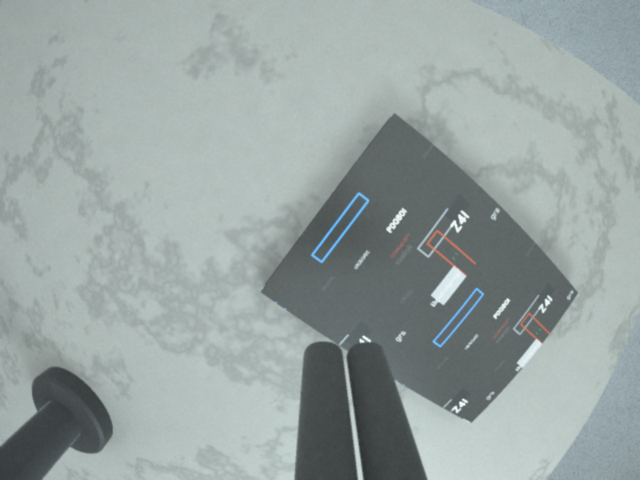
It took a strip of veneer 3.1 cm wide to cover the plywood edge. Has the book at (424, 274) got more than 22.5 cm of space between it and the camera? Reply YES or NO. NO
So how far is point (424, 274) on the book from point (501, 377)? Approximately 10.6 cm.
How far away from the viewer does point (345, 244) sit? Estimated at 18 cm.
